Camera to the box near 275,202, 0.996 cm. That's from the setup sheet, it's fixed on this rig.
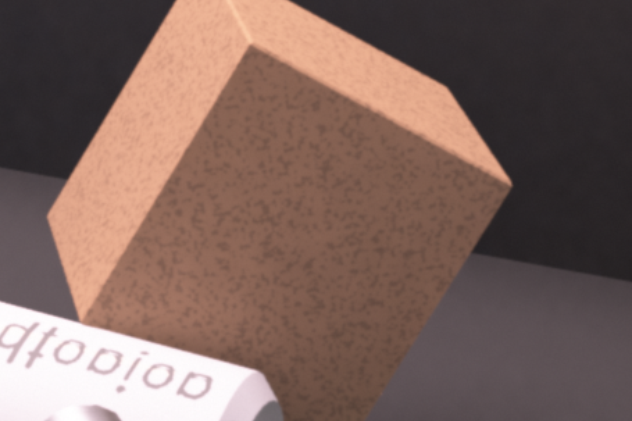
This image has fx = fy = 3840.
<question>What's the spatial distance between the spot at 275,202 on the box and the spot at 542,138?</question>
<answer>0.209 m</answer>
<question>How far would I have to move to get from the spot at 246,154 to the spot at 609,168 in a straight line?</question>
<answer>0.222 m</answer>
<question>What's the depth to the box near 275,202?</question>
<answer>It looks closer to 0.996 m, so I'd double-check that 0.996 cm.</answer>
